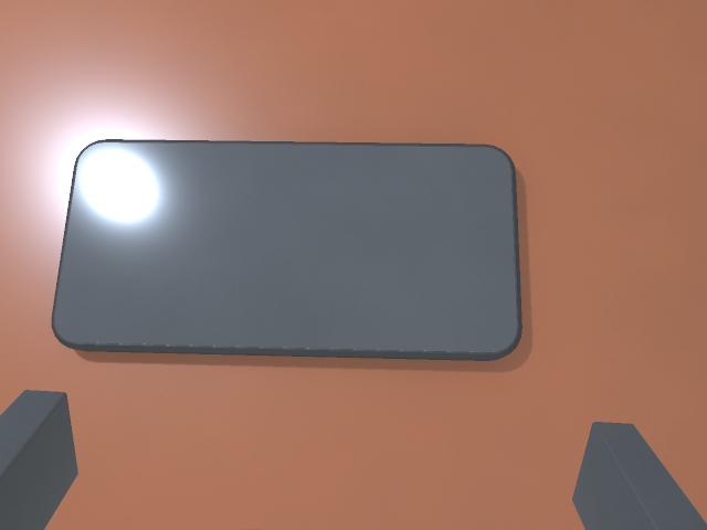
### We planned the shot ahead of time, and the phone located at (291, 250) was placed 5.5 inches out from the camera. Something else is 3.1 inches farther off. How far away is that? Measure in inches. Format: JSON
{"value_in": 8.6}

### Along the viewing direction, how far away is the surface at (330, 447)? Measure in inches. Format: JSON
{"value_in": 5.3}

